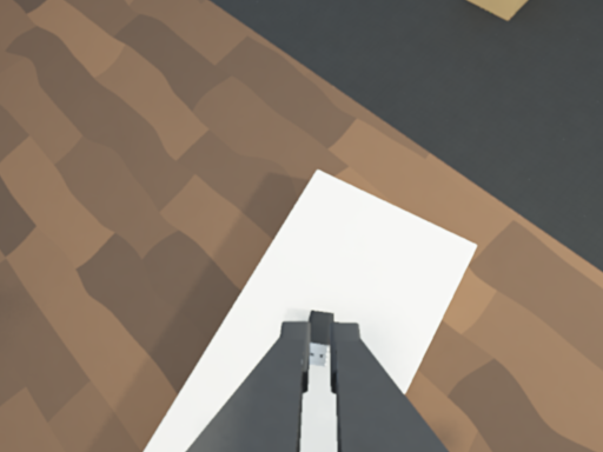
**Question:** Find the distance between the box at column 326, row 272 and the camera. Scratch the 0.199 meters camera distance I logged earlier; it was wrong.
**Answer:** 0.205 meters

